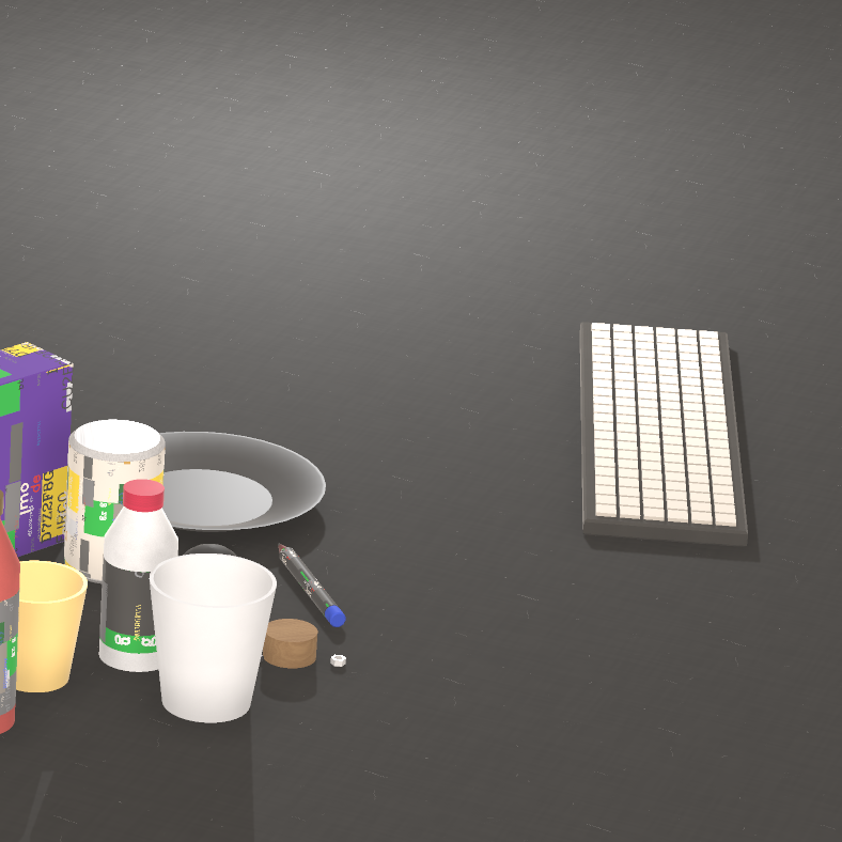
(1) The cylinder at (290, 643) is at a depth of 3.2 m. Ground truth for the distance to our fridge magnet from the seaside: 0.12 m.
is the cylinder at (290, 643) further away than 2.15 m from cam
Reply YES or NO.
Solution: YES.
